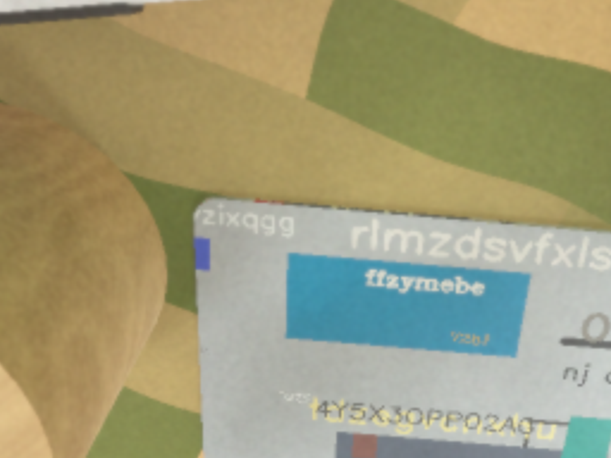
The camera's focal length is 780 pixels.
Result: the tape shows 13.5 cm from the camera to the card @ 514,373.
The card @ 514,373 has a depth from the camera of 13.5 cm.
